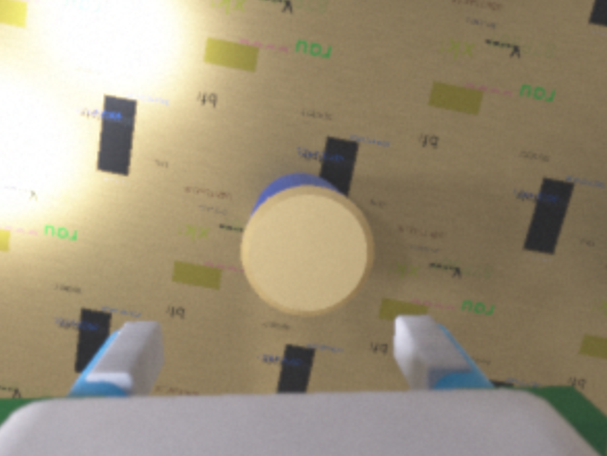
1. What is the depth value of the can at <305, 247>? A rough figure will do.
25 centimetres
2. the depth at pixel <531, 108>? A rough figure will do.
37 centimetres
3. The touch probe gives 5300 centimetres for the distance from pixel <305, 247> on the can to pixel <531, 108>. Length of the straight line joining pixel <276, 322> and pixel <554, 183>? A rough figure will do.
22 centimetres
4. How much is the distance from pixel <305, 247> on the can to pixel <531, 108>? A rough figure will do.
I think there's been a mix-up: it looks like 21 centimetres, not 5300 centimetres.
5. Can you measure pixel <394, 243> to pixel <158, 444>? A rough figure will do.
33 centimetres
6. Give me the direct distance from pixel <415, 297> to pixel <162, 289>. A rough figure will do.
19 centimetres
